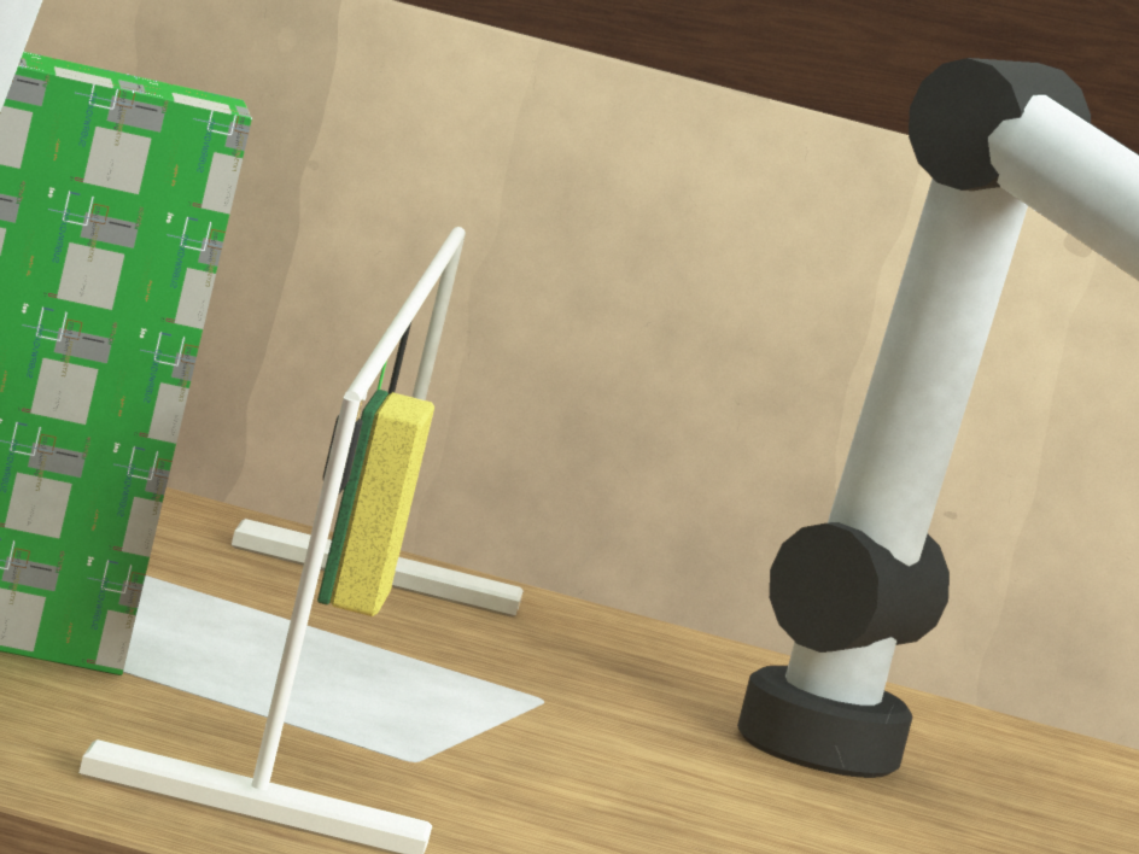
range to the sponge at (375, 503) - 2.79 m
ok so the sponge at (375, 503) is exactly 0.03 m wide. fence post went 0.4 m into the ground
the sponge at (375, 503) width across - 0.03 m
